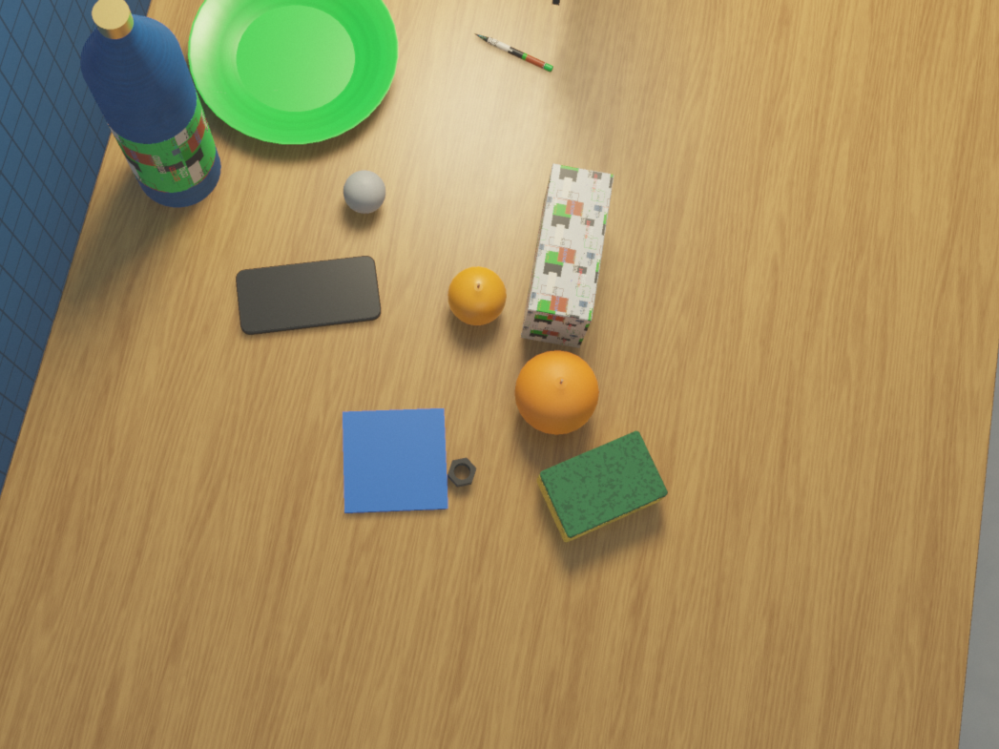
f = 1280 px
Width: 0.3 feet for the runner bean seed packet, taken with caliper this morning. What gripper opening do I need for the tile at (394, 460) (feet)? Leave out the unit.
0.3
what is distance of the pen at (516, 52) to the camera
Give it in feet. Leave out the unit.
4.6
